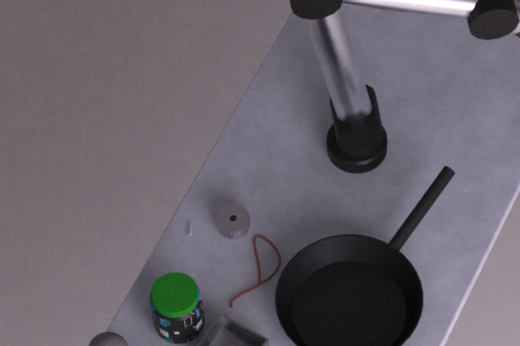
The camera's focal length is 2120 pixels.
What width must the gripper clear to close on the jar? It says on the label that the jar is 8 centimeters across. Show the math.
True size ≈ 8.0 cm (given)
There's nothing to calculate: the width is 8.0 cm.
